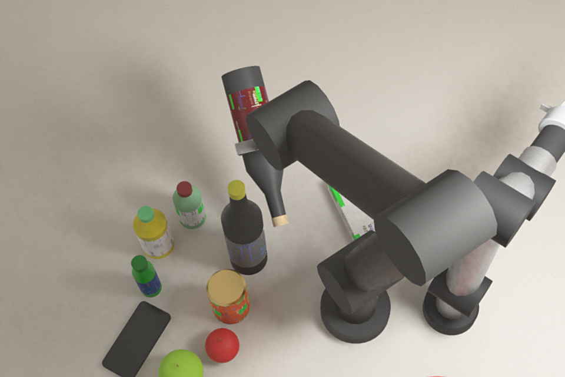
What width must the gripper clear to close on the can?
0.07 m or so.
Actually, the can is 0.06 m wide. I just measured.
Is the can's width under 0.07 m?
Yes.
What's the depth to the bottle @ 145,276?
Depth: 1.27 m.
